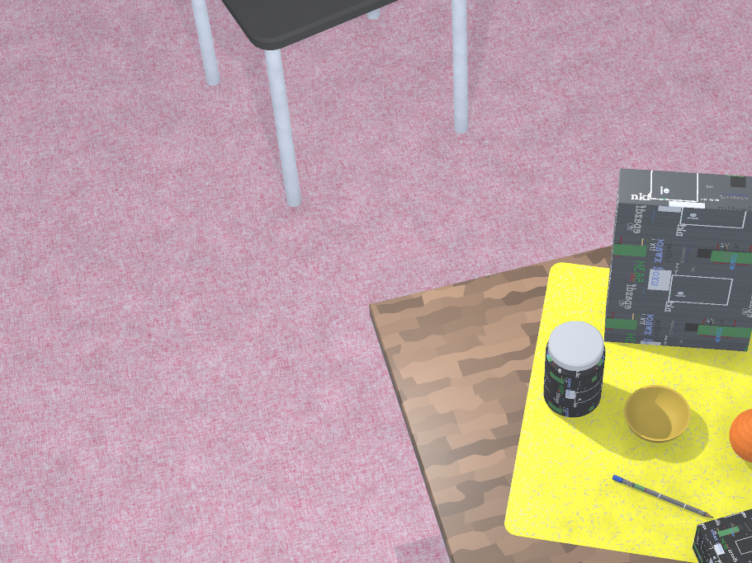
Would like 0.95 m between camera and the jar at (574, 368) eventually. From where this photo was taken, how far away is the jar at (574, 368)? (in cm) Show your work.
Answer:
True size ≈ 7.3 cm
Endpoints: (545, 366), (602, 371)
Size in the image = √((602 − 545)² + (371 − 366)²) = 57 px
Focal length ≈ 1670 px
Distance = focal length × true size / size in the image = 1670 × 7.3 / 57 = 213.9 cm
